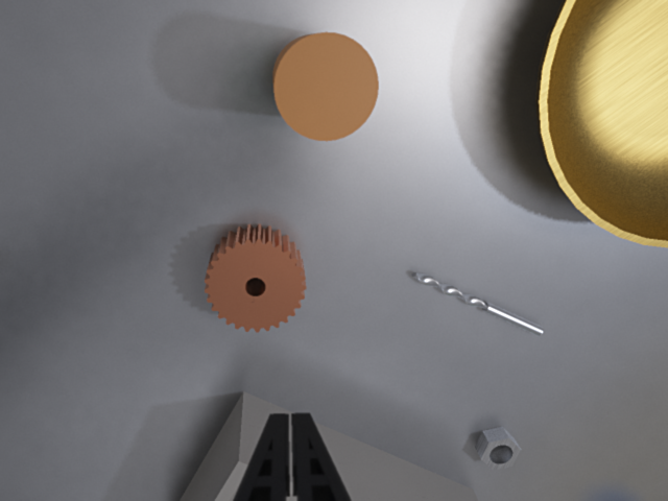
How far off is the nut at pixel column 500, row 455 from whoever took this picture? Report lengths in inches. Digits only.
12.7
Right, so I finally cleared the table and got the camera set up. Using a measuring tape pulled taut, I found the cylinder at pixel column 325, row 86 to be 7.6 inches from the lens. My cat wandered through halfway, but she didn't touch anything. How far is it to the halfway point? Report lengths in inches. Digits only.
3.8
